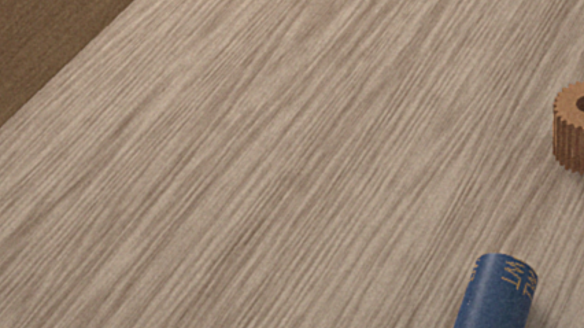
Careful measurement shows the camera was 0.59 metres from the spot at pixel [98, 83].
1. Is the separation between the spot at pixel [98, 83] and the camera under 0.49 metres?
No
